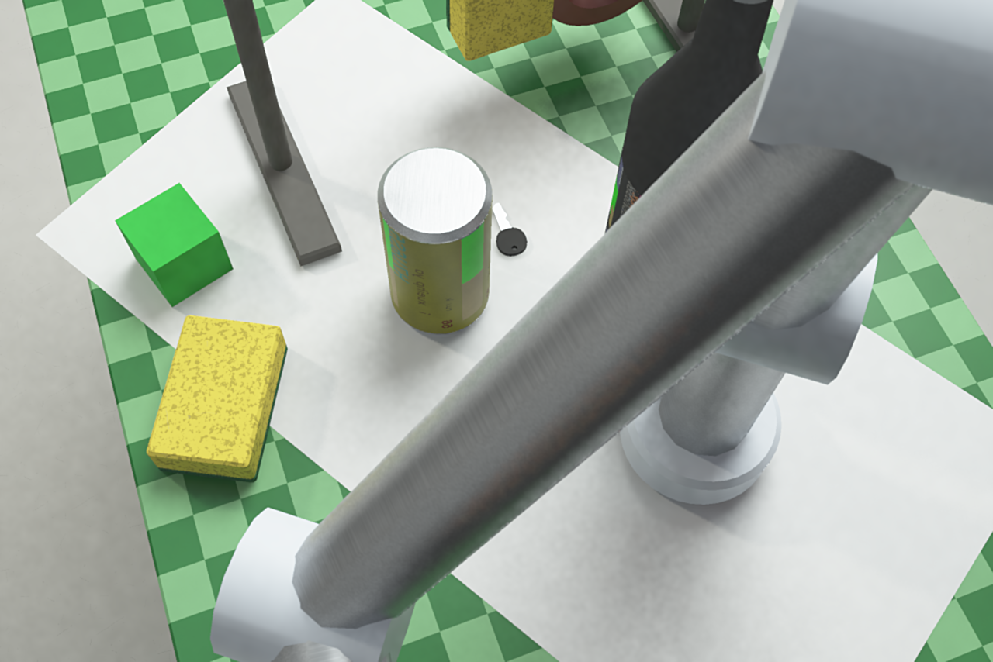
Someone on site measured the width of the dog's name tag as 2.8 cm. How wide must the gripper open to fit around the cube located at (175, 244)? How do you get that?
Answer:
Distance: about 67.8 cm
Edges: (140, 265), (211, 221)
Span in pixels = sqrt((211 - 140)^2 + (265 - 221)^2) = 84 px
Focal length: about 1070 px
Physical span = distance * span in pixels / focal length = 67.8 * 84 / 1070 = 5.3 cm
